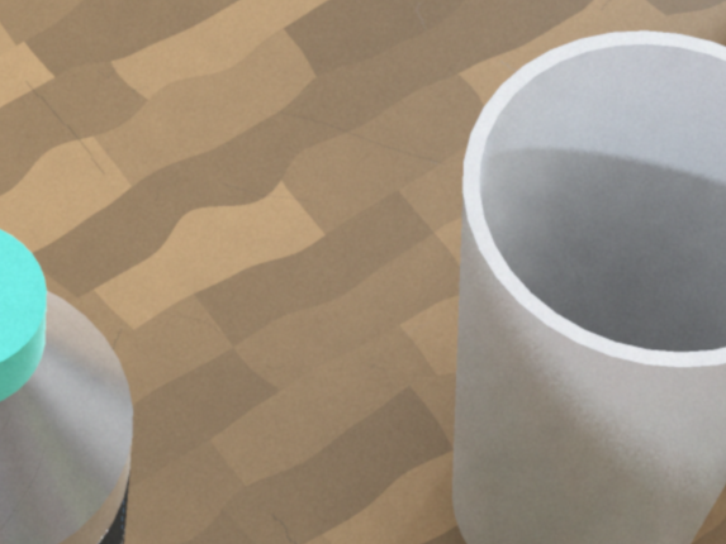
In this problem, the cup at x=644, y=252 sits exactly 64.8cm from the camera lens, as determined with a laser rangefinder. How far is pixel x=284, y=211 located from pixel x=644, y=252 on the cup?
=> 8.9cm
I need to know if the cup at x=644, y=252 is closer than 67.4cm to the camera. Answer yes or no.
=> Yes
